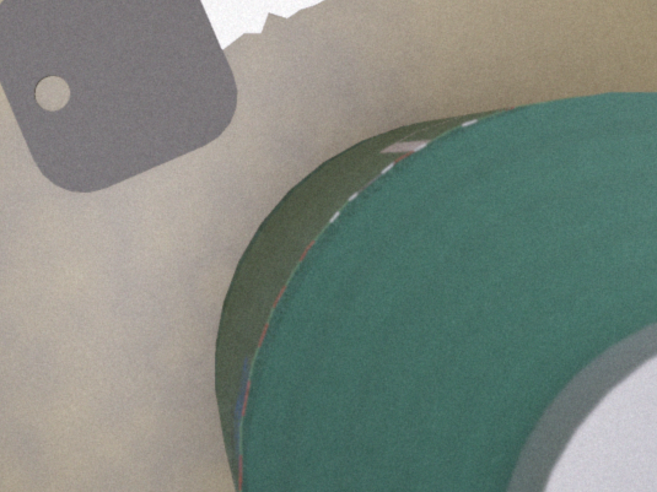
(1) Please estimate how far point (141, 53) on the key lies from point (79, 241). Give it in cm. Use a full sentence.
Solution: Taking depth into account, point (141, 53) on the key and point (79, 241) are 2.2 cm apart.
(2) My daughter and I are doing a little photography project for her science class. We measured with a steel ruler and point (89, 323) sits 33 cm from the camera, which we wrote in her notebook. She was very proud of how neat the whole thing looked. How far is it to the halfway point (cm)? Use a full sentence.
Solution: That would be 16.5 cm.
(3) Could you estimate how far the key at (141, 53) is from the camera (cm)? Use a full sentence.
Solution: The z-distance from the camera to the key at (141, 53) is 32.7 cm.
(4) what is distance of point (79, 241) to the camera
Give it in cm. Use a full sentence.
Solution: Along the camera's viewing axis, point (79, 241) is 33 cm out.
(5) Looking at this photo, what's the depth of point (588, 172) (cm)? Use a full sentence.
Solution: The distance between the lens and point (588, 172) is 20 cm.
